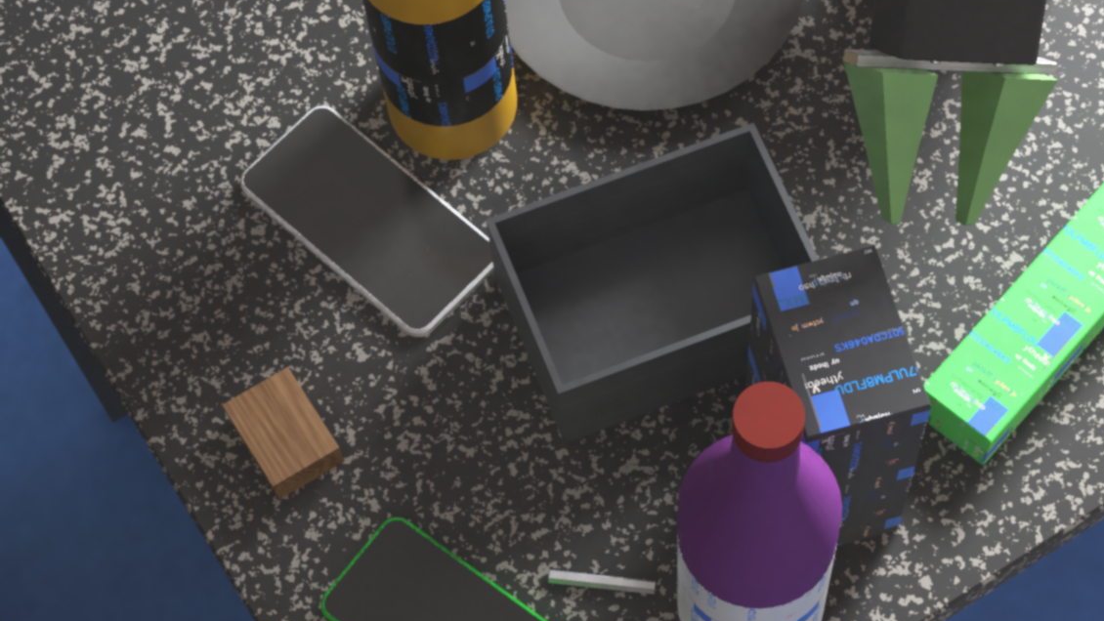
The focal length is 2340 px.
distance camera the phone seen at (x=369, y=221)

1.34 meters.

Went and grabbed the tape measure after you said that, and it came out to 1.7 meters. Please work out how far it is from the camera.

1.7 meters.

